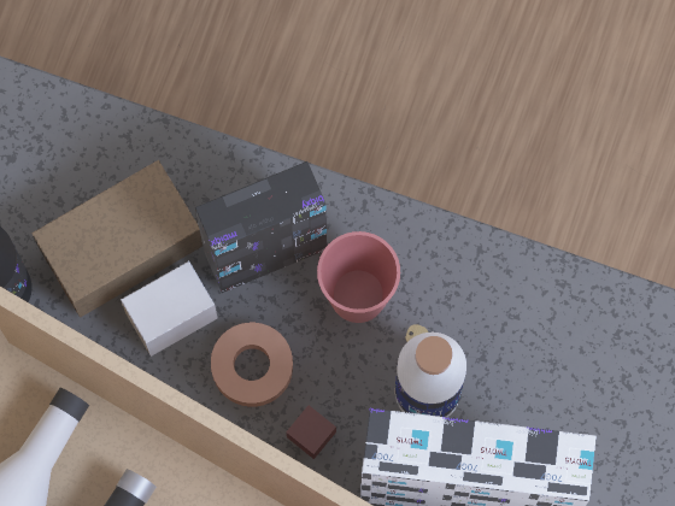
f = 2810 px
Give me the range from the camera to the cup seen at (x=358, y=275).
2.47 m
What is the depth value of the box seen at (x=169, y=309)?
2.41 m
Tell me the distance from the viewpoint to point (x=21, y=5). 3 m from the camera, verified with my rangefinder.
3 m
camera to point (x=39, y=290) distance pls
2.25 m
